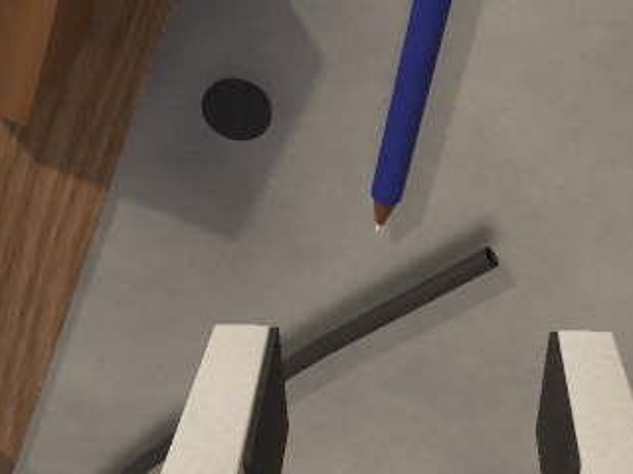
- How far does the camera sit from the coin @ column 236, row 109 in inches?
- ~8.9 inches.
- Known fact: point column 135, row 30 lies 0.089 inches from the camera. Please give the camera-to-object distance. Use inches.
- It looks closer to 8.4 inches, so I'd double-check that 0.089 inches.
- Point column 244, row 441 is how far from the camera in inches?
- ~3.7 inches.
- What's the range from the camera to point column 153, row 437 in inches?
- ~12.9 inches.
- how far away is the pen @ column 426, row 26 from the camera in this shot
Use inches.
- ~7.7 inches.
